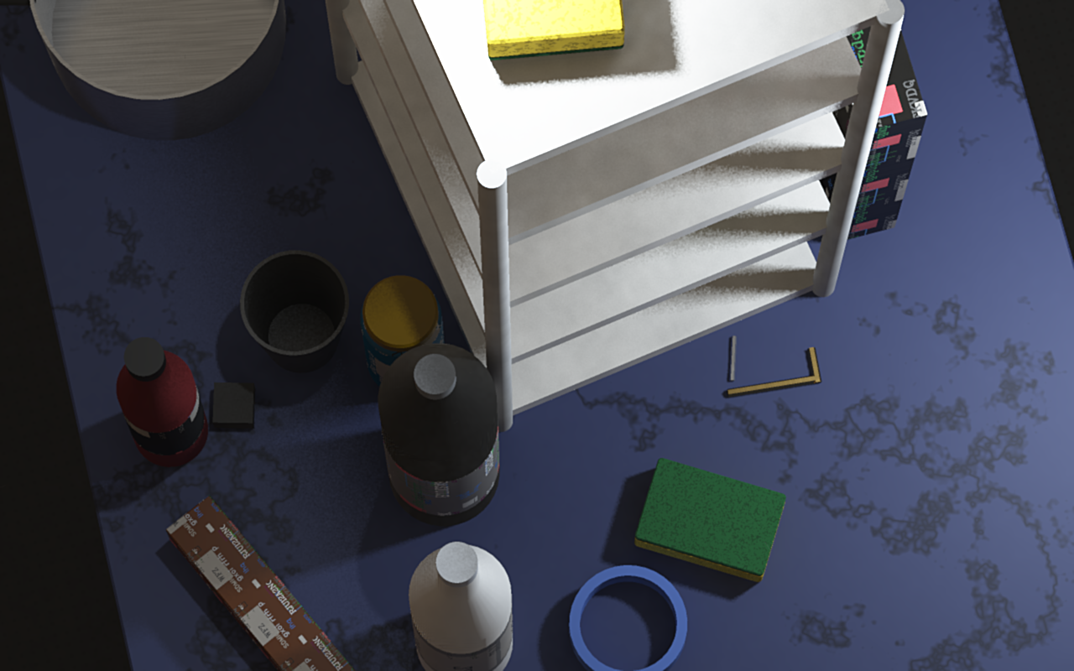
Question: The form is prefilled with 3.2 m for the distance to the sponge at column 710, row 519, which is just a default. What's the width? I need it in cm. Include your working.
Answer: Depth ≈ 327.1 cm
Opposite edges: (696, 563), (722, 475)
Apparent span = √((722 − 696)² + (563 − 475)²) = 92 px
Focal length ≈ 4170 px
Actual span = depth × apparent span ÷ focal length = 327.1 × 92 ÷ 4170 = 7.2 cm
